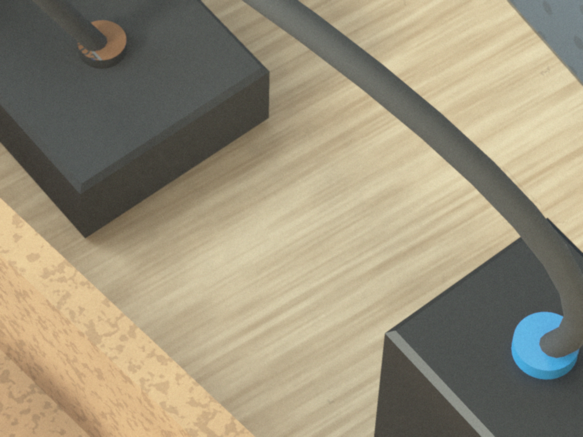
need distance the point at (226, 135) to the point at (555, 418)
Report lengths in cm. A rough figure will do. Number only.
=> 22
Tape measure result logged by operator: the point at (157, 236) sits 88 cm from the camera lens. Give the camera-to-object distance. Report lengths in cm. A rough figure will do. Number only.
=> 88
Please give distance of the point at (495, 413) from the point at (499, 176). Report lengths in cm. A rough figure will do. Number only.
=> 9
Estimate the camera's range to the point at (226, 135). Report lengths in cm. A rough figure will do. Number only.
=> 89
